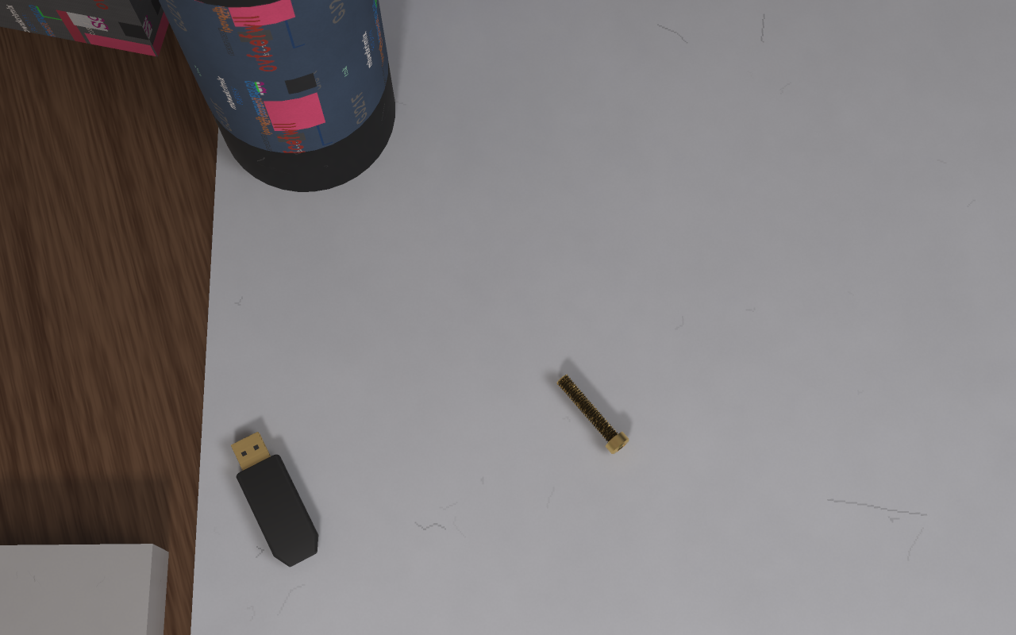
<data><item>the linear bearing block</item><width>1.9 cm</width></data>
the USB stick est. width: 1.9 cm
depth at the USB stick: 50.6 cm
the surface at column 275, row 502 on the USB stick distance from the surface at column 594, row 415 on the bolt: 13 cm
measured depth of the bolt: 51.8 cm
